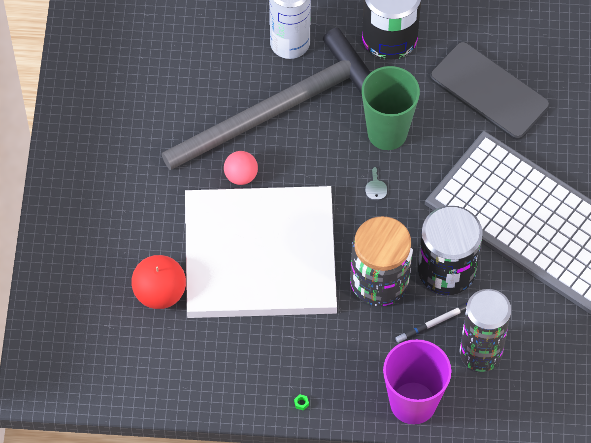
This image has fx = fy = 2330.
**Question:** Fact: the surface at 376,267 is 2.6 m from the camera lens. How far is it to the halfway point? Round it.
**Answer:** 1.3 m.

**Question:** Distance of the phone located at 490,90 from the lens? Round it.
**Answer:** Approximately 2.8 m.

